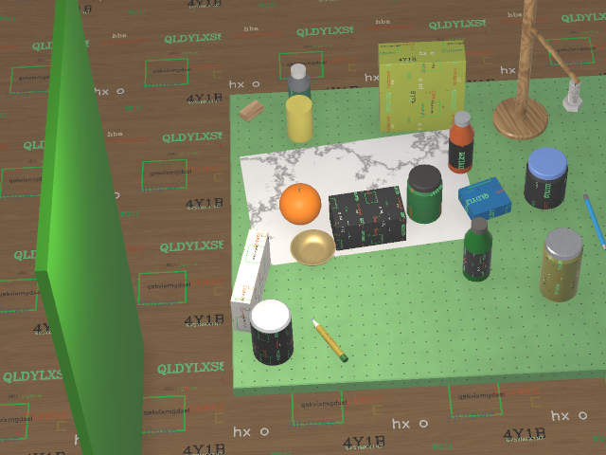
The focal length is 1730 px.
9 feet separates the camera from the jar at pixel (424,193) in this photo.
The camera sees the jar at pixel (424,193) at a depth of 9 feet.
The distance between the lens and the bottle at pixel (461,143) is 9 feet.
